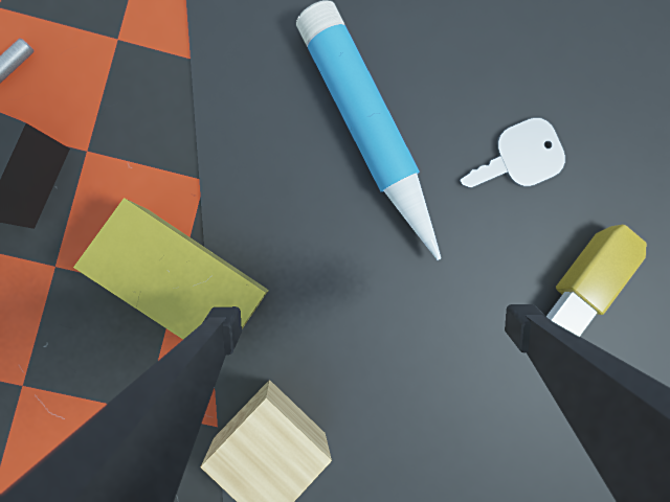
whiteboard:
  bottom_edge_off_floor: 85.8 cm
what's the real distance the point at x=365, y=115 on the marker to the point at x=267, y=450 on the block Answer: 13.5 cm.
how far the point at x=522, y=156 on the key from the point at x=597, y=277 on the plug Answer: 6.2 cm.
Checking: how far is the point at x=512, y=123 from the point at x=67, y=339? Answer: 21.6 cm.
